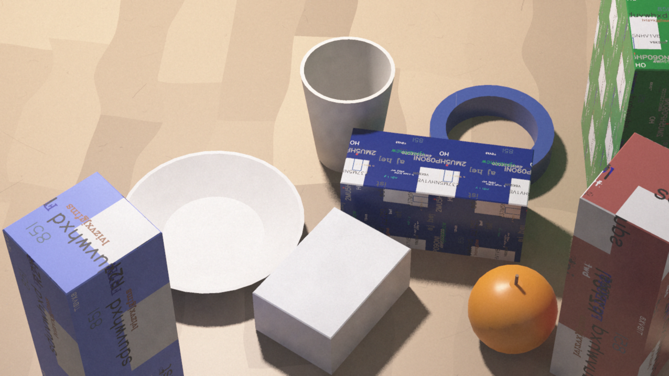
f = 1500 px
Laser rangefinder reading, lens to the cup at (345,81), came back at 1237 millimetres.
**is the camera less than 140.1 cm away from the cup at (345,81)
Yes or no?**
yes

